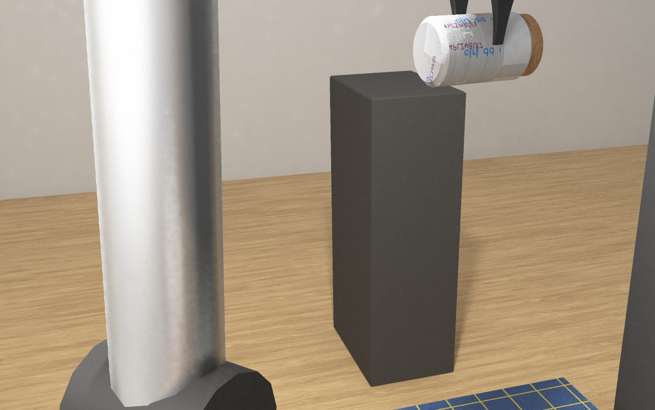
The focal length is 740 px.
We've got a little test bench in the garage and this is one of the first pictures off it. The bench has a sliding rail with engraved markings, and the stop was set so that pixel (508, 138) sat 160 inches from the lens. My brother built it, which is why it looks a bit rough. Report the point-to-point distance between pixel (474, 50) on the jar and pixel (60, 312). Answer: I get 78.4 inches.
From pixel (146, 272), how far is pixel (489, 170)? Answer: Straight line: 140.2 inches.
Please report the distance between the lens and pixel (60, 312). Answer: That's 95.7 inches.
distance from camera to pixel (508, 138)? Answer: Using the given value, 160 inches.
